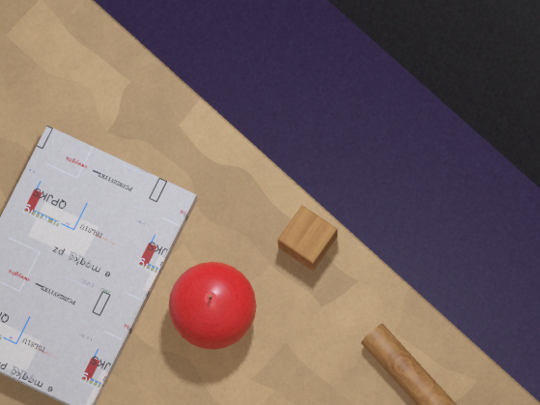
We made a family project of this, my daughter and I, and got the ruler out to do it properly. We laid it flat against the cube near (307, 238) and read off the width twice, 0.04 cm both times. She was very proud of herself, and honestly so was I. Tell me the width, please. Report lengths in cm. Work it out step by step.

0.04 cm can't be right, so I'll go by the picture.
Depth ≈ 211.7 cm
Edges: (288, 225), (326, 251)
Span in pixels = sqrt((326 - 288)^2 + (251 - 225)^2) = 46 px
Focal length ≈ 2540 px
Actual span = depth * span in pixels / focal length = 211.7 * 46 / 2540 = 3.8 cm
